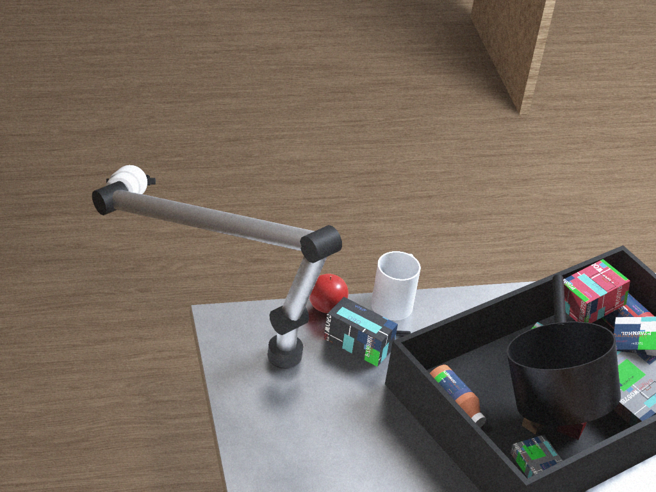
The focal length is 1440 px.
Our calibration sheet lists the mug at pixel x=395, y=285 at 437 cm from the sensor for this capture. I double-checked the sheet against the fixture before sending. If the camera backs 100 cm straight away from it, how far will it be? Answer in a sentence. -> That comes to 537 cm.
